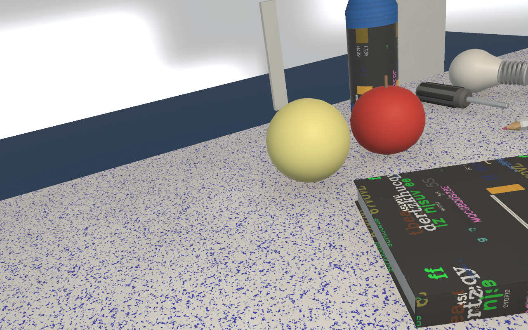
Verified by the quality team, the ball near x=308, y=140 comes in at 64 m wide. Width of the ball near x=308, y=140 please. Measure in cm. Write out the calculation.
64 m can't be right, so I'll go by the picture.
Distance ≈ 31.6 cm
Endpoints: (266, 140), (350, 140)
Size in pixels = 350 - 266 = 84 px
Focal length ≈ 420 px
Real size = distance × size in pixels / focal length = 31.6 × 84 / 420 = 6.3 cm
